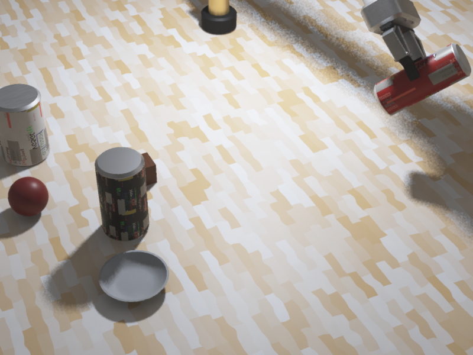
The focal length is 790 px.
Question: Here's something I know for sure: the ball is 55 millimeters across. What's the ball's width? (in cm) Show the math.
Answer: Actual size: about 5.5 cm (as stated)
No estimate is needed, so the answer is 5.5 cm.
